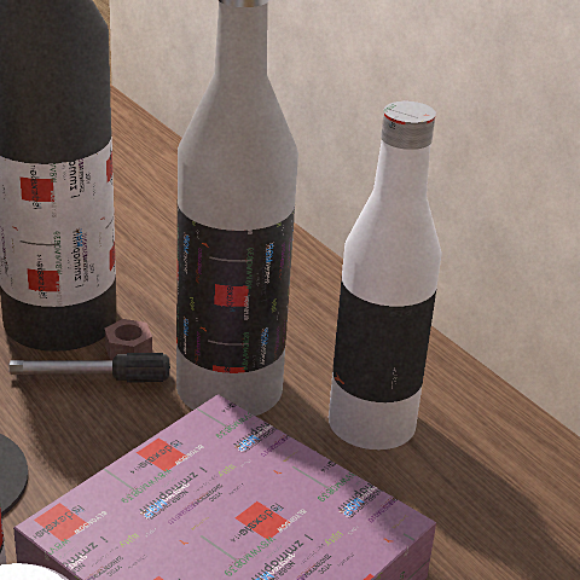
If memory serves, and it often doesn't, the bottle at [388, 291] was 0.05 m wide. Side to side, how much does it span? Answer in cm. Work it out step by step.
Distance from the camera ≈ 72.1 cm
Endpoints: (343, 269), (436, 281)
Span in pixels = √((436 − 343)² + (281 − 269)²) = 94 px
Focal length ≈ 1160 px
Real span = distance from the camera × span in pixels / focal length = 72.1 × 94 / 1160 = 5.8 cm
